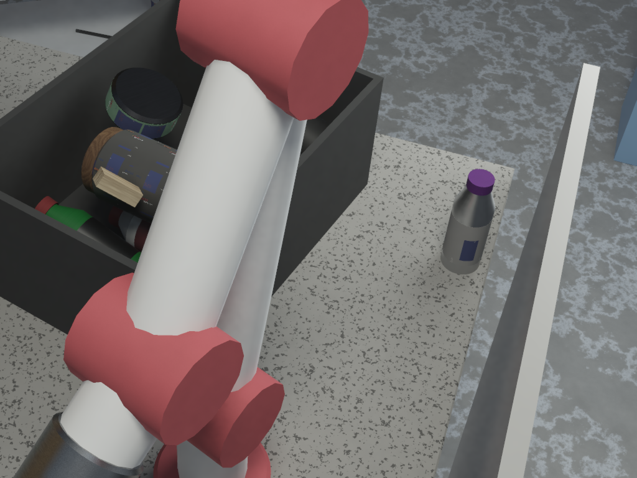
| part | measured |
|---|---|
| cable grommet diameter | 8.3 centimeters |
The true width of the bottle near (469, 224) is 4.6 centimeters.
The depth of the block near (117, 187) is 103.9 centimeters.
